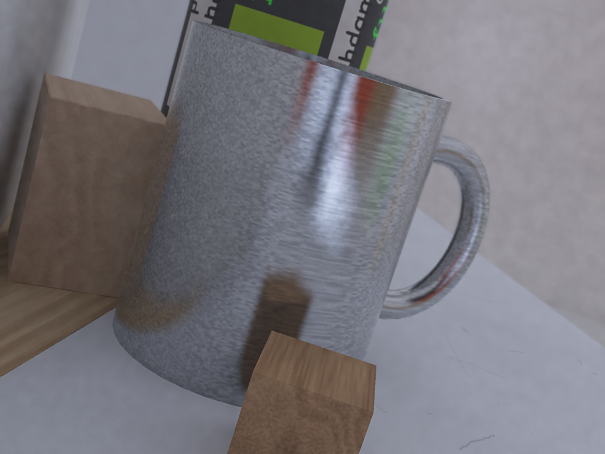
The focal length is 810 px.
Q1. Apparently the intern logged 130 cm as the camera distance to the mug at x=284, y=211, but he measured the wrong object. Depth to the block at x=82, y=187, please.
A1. 24.7 cm.

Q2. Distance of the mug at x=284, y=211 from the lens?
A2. 20.4 cm.

